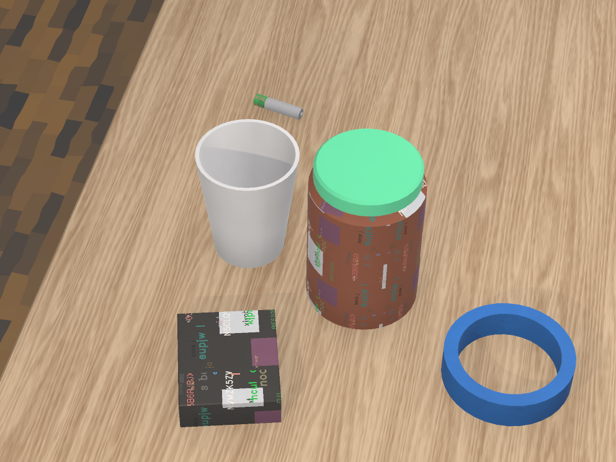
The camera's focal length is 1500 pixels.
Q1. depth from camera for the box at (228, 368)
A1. roughly 108.1 cm

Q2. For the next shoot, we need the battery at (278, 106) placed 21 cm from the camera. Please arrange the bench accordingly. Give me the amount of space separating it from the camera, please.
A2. roughly 130.5 cm

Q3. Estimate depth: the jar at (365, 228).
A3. roughly 105.6 cm

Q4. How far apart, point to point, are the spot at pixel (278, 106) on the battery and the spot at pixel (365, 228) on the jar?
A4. roughly 27.9 cm

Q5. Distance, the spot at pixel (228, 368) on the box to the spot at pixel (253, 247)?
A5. roughly 12 cm

